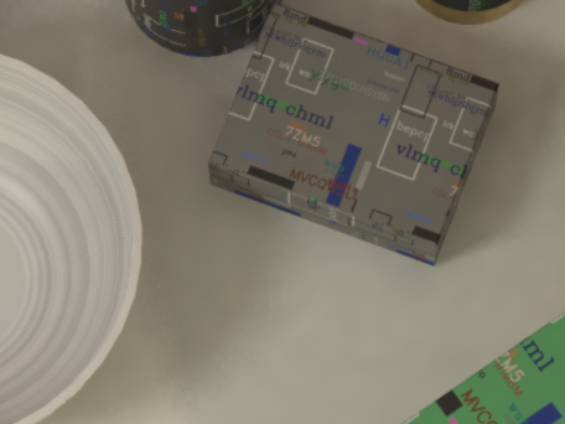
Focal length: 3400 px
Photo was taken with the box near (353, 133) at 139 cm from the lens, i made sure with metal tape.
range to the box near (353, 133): 139 cm
